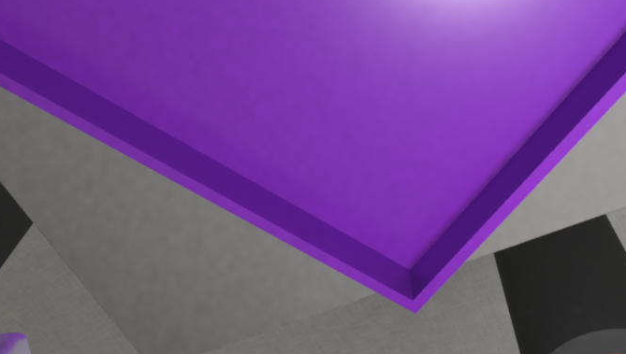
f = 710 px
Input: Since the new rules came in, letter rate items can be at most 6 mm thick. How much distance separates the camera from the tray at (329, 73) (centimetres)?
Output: About 34.8 cm.
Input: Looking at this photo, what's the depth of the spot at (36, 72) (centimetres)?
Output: About 34.6 cm.
